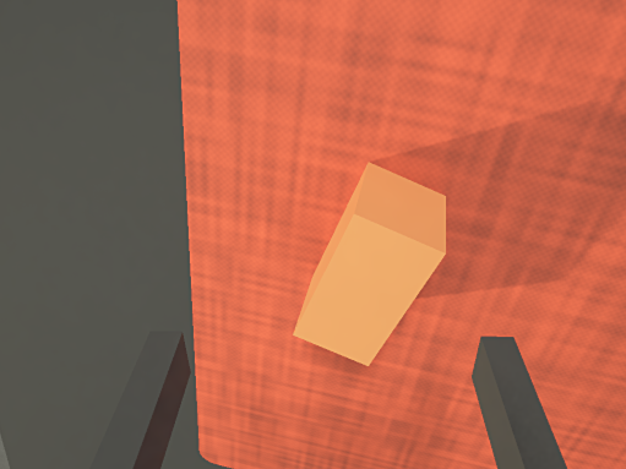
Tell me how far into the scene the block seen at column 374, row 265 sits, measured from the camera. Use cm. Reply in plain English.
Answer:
Measured from the camera, the block seen at column 374, row 265 is 16.6cm away.
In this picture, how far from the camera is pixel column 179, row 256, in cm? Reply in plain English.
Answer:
The camera sees pixel column 179, row 256 at a depth of 23.2cm.
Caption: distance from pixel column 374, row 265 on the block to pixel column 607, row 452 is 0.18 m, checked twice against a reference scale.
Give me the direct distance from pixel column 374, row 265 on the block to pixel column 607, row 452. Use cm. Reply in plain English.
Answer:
The Euclidean distance from pixel column 374, row 265 on the block to pixel column 607, row 452 measures 18cm.
